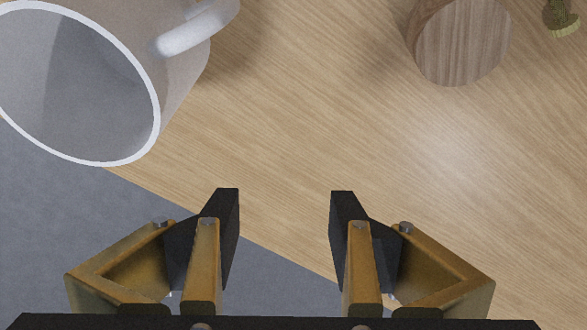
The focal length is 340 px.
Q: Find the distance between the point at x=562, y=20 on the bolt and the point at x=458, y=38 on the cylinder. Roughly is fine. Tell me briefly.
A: I get 0.07 metres.
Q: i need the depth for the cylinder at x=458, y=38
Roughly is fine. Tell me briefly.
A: Looks like 0.18 metres.
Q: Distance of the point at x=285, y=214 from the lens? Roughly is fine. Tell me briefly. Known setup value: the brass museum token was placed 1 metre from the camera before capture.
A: Around 0.32 metres.
